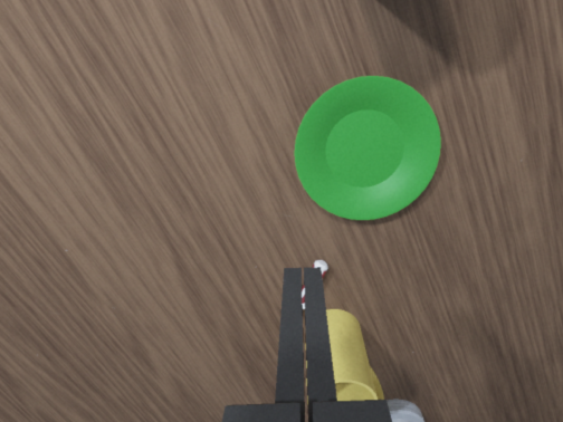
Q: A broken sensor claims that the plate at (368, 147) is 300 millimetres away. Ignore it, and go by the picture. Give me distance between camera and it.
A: 356 millimetres.
